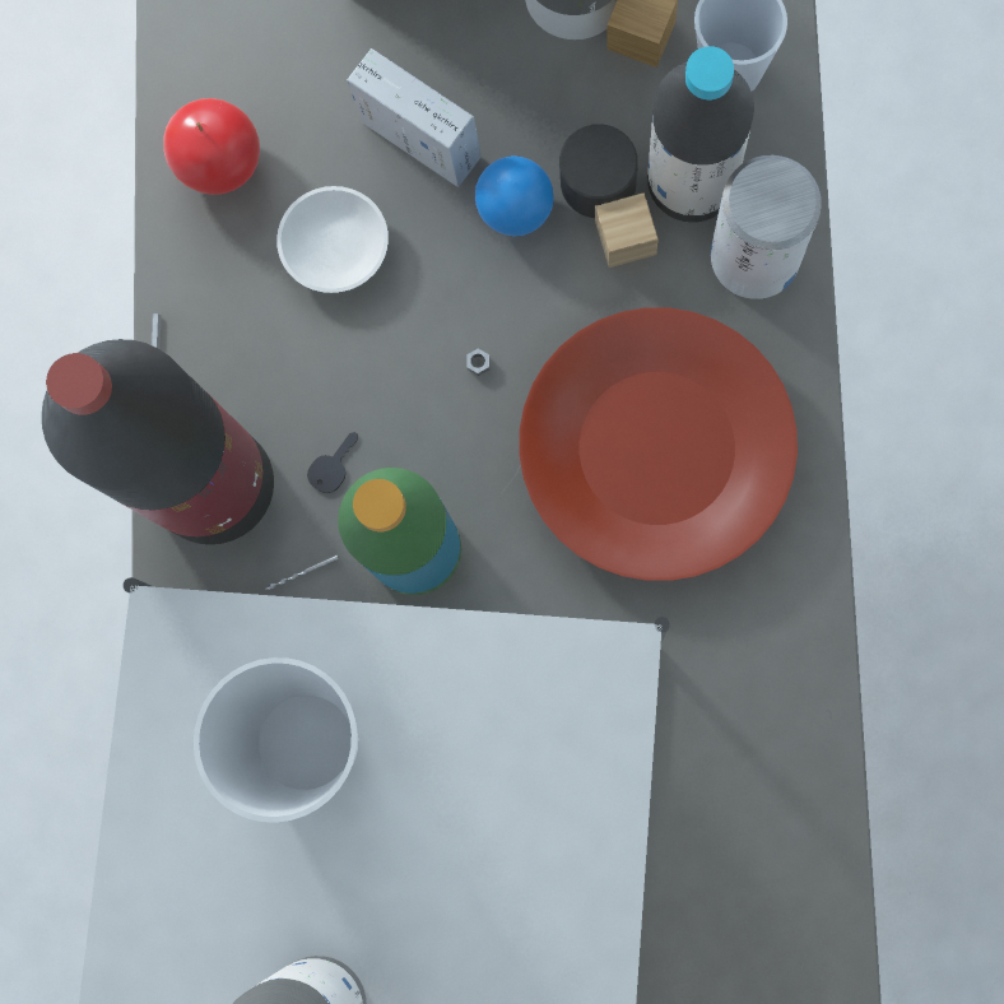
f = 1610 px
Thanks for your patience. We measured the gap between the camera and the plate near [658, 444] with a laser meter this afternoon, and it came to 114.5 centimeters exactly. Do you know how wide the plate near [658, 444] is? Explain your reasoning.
Distance = 114.5 cm (your figure)
Opposite edges: (519, 444), (796, 444)
Span in pixels = 796 - 519 = 277 px
Physical span = distance * span in pixels / focal length = 114.5 * 277 / 1610 = 19.7 cm
